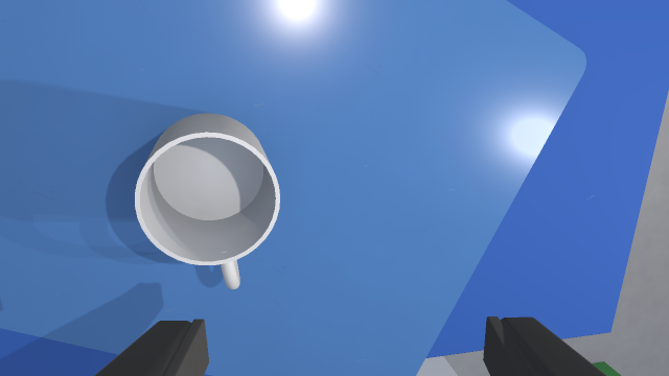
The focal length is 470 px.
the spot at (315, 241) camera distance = 42 cm
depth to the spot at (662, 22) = 44.3 cm
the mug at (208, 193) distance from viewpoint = 37.9 cm
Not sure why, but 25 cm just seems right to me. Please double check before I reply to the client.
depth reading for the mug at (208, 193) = 37.9 cm
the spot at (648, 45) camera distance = 44.7 cm
